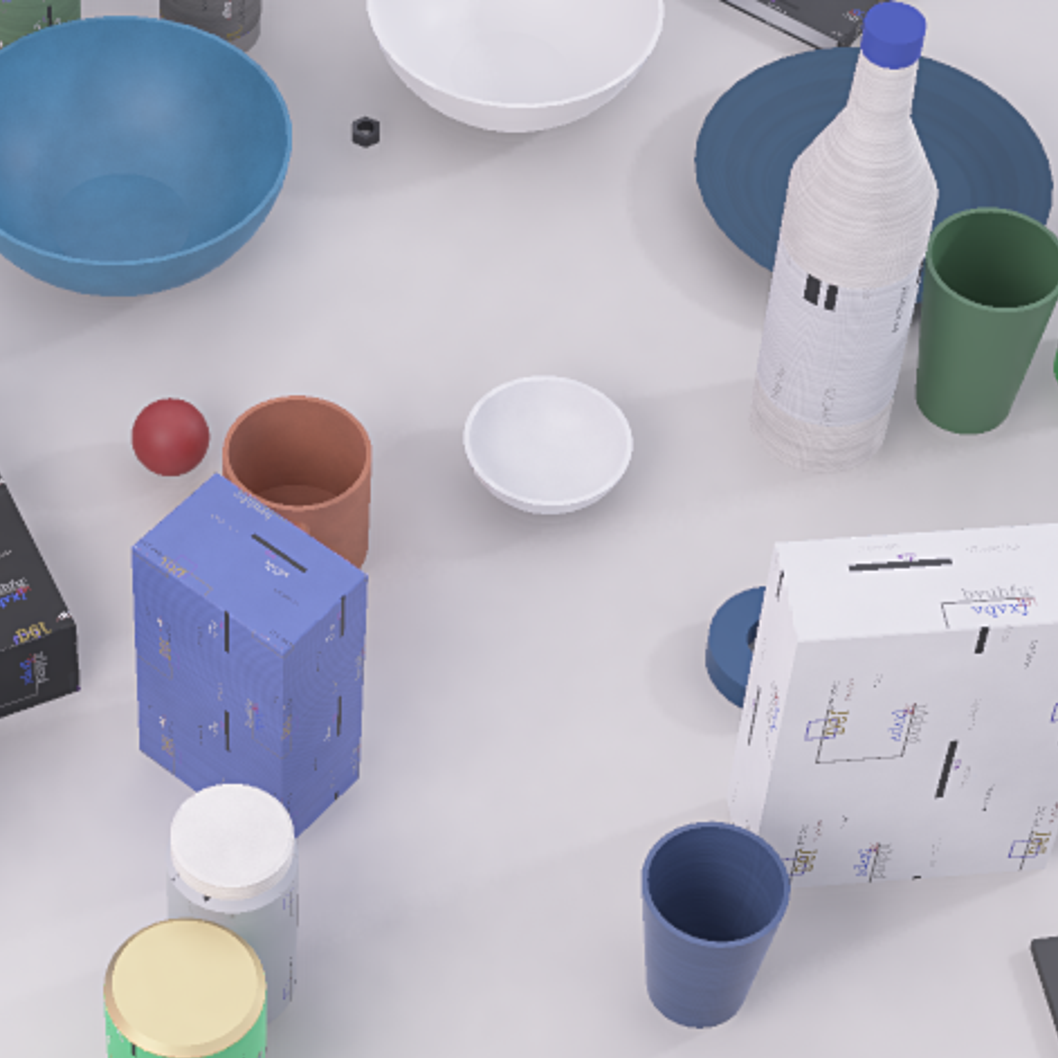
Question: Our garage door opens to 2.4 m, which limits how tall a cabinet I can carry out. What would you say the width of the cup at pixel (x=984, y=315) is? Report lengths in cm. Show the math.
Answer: Distance from the camera ≈ 187.8 cm
Edges: (923, 296), (1037, 344)
Size in pixels = sqrt((1037 - 923)^2 + (344 - 296)^2) = 124 px
Focal length ≈ 3520 px
Physical size = distance from the camera * size in pixels / focal length = 187.8 * 124 / 3520 = 6.6 cm
